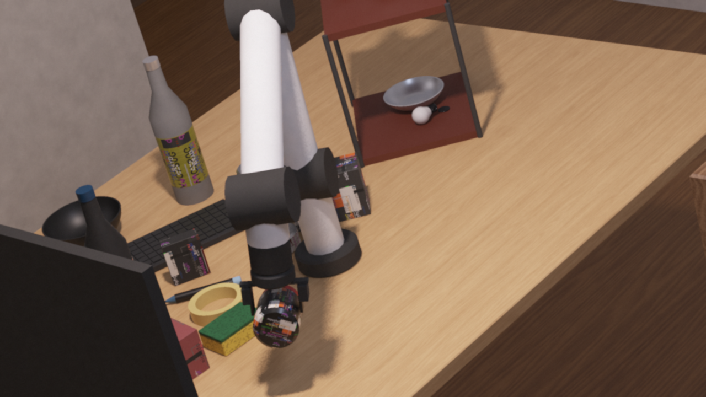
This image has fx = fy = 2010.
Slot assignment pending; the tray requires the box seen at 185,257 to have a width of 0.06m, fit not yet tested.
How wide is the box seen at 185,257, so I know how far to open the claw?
My estimate is 0.07m.
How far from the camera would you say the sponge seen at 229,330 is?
About 3.38m from the camera.
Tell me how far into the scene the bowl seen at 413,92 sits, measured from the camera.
The bowl seen at 413,92 sits about 4.03m away.
